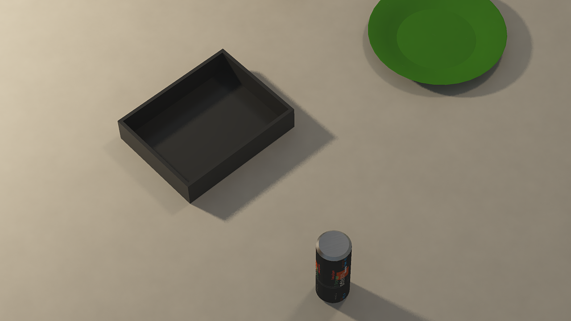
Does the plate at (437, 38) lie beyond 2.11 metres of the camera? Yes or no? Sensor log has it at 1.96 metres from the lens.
no
